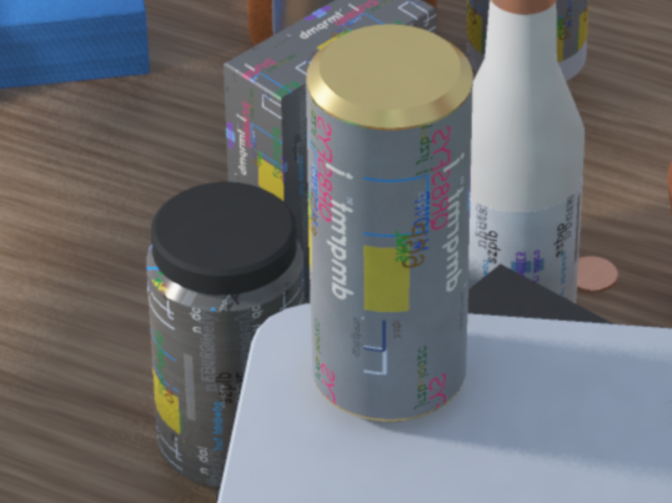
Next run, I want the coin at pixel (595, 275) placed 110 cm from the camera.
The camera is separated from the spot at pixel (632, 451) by 105.5 cm.
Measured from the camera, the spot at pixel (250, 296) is 137 cm away.
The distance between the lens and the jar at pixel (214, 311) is 136.8 cm.
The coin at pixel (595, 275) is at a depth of 155.4 cm.
